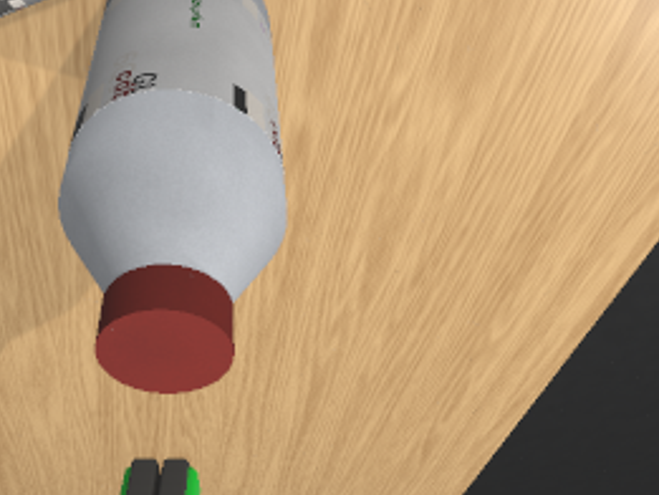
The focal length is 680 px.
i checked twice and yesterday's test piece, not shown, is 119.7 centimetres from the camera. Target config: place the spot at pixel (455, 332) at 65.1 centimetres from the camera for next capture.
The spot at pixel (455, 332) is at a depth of 38.3 centimetres.
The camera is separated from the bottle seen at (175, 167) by 15.3 centimetres.
